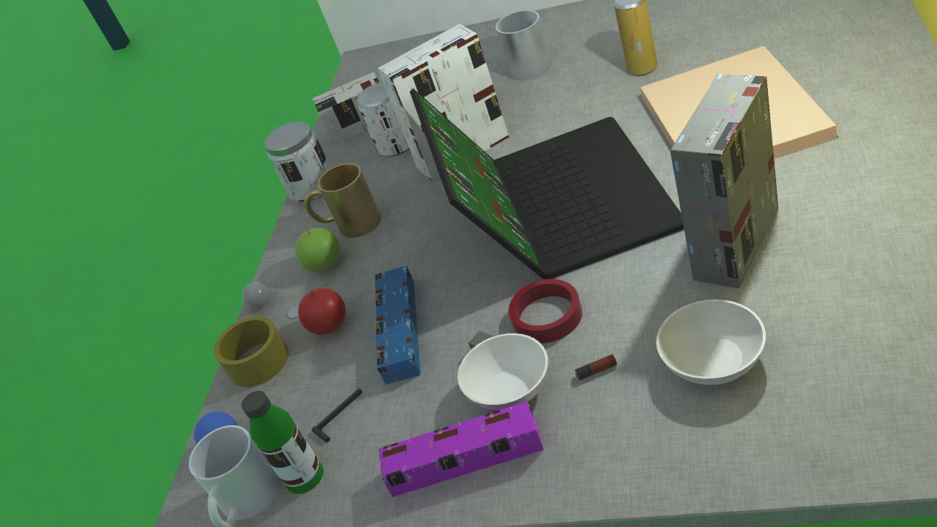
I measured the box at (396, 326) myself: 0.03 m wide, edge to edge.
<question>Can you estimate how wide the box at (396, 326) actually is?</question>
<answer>0.03 m</answer>
